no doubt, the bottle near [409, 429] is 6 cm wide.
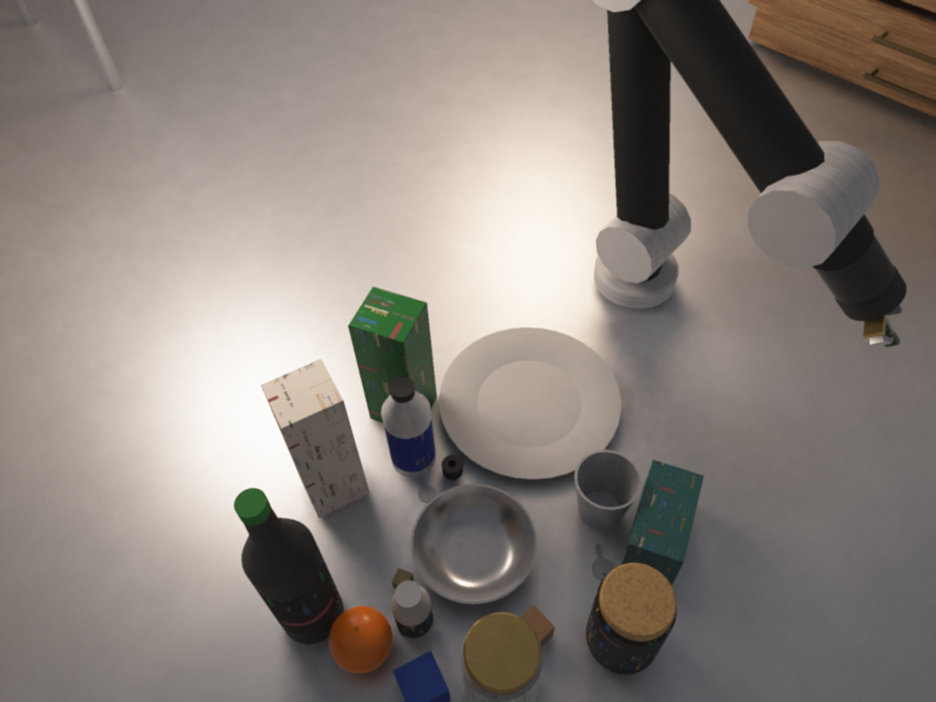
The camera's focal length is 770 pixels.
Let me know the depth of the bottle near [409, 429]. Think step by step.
Real size = 6.0 cm (given)
Endpoints: (385, 431), (431, 422)
Size in pixels = sqrt((431 - 385)^2 + (431 - 422)^2) = 47 px
Depth = focal length * real size / size in pixels = 770 * 6.0 / 47 = 98.3 cm
